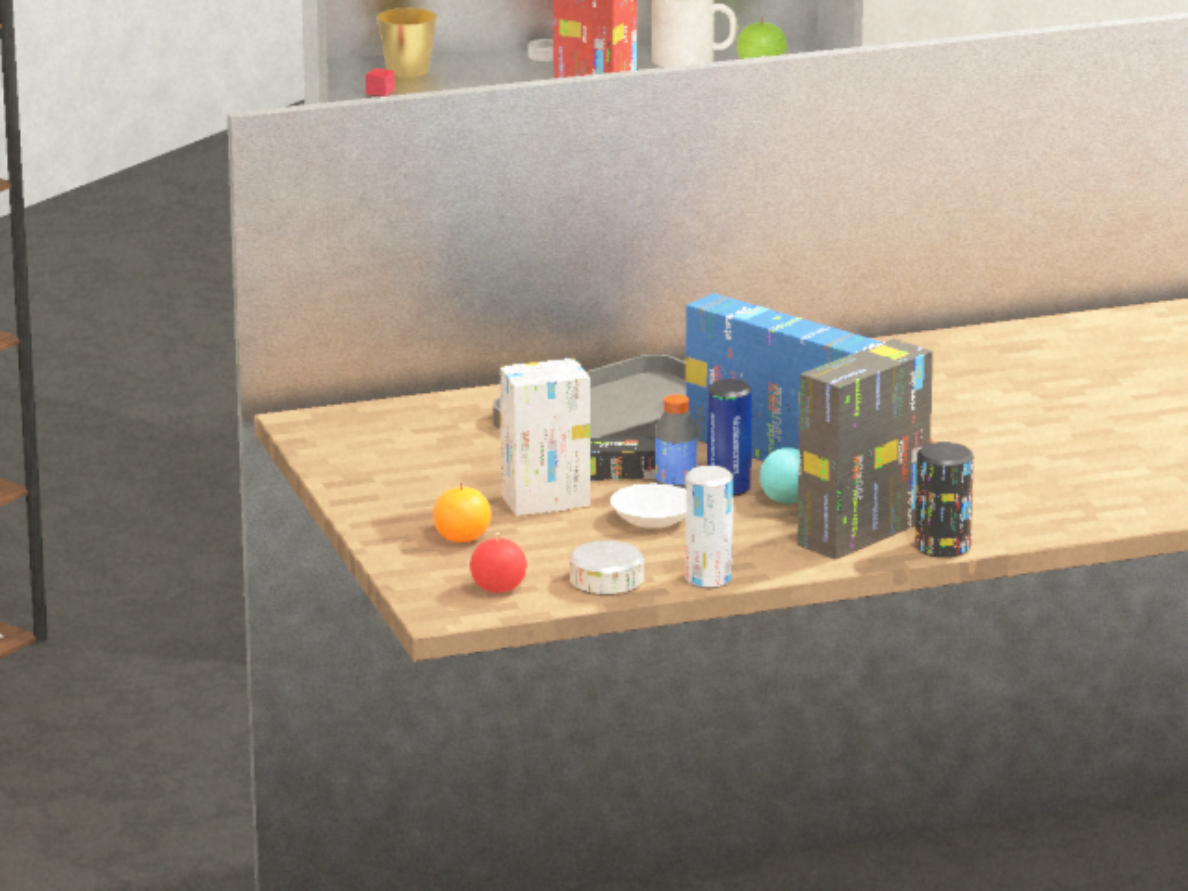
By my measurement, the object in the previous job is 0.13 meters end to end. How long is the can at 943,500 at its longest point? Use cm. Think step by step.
Depth ≈ 519.6 cm
Endpoints: (942, 557), (945, 442)
Apparent span = √((945 − 942)² + (557 − 442)²) = 115 px
Focal length ≈ 4490 px
Real span = depth × apparent span / focal length = 519.6 × 115 / 4490 = 13.3 cm
